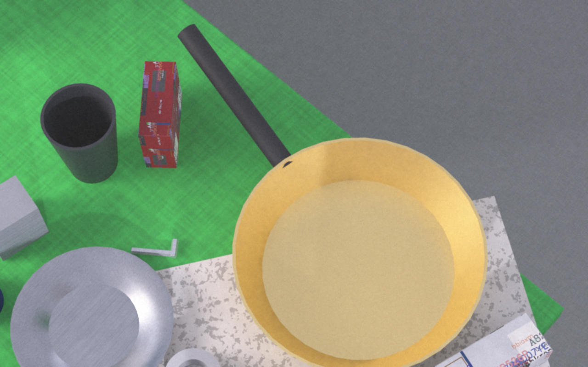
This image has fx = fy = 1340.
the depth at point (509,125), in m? 2.04 m
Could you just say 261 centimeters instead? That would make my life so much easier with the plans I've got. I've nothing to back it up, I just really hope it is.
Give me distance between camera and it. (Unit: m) 2.04 m
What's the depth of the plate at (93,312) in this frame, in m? 1.28 m
